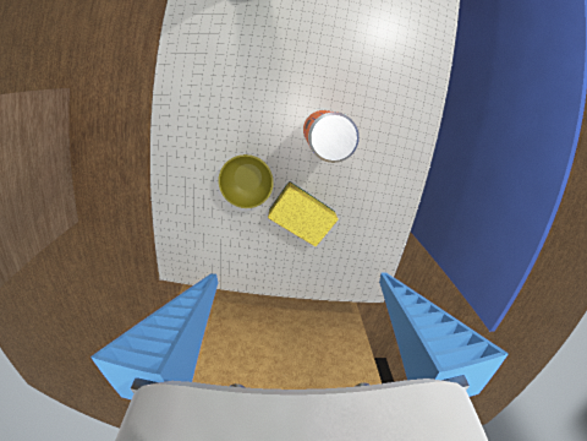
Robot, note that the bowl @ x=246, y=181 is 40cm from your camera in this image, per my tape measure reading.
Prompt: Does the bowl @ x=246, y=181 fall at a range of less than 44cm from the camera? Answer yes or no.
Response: yes

